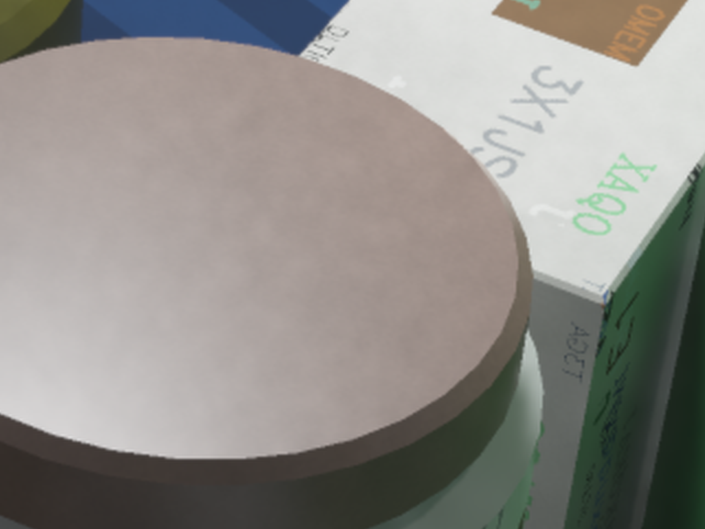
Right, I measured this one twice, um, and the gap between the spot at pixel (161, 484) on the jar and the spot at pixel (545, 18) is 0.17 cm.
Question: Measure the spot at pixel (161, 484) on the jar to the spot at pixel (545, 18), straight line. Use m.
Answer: That 0.17 cm doesn't fit this picture. I'd estimate 0.166 metres.

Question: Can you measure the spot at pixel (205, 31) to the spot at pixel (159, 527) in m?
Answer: 0.31 metres.

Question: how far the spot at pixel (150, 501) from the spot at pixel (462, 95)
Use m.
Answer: 0.143 metres.

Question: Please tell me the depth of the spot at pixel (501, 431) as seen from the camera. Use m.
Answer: 0.419 metres.

